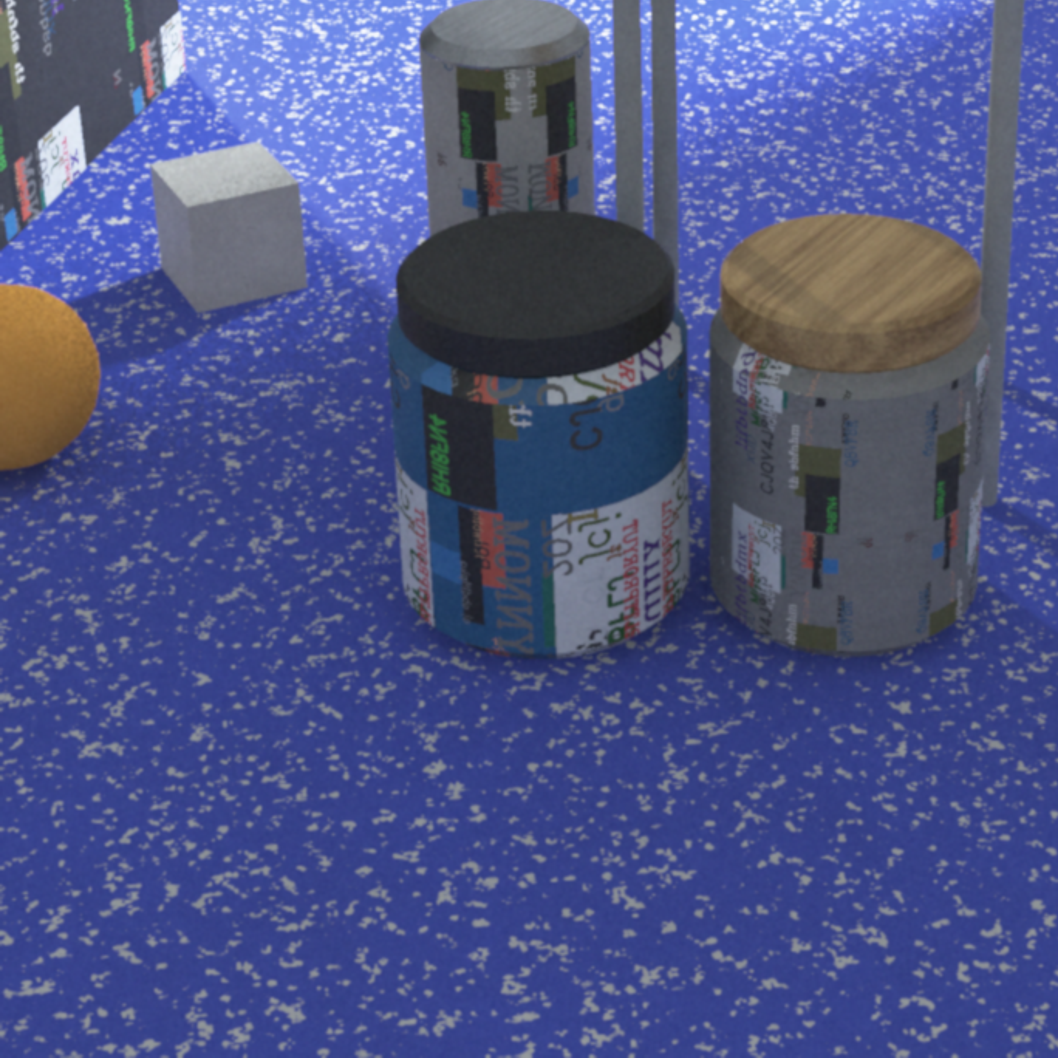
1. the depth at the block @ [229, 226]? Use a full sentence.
The depth of the block @ [229, 226] is 90.9 cm.
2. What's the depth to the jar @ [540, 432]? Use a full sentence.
The range from the camera to the jar @ [540, 432] is 68.4 cm.
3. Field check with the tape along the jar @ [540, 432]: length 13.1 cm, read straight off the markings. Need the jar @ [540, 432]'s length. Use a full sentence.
The span of the jar @ [540, 432] along its longest direction is 13.1 cm.
